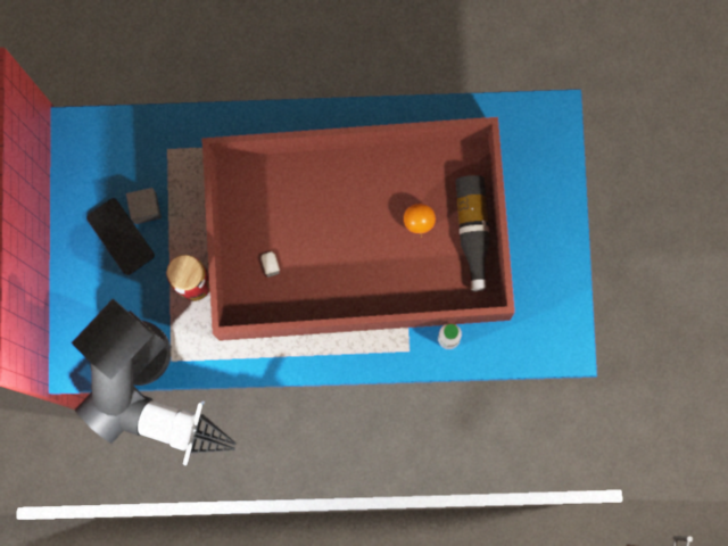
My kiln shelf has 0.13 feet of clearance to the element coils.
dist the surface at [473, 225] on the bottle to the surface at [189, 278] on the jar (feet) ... 1.9
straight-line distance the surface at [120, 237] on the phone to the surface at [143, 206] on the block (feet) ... 0.3
